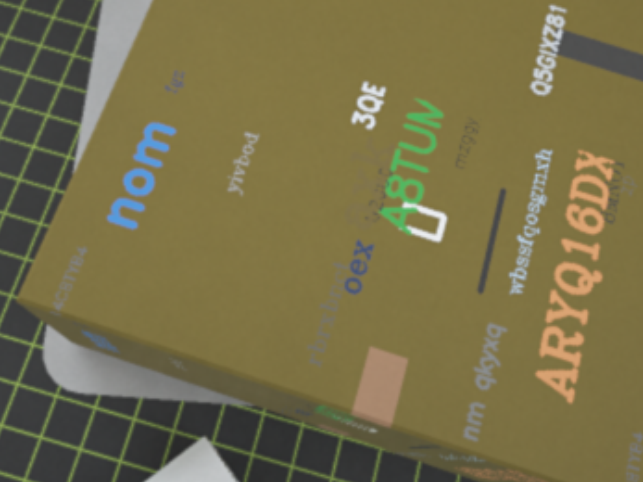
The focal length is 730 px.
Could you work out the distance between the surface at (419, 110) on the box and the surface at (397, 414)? approximately 6.2 cm
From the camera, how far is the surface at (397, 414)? approximately 13.7 cm
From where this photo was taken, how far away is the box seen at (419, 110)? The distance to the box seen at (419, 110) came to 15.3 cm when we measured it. 15.3 cm
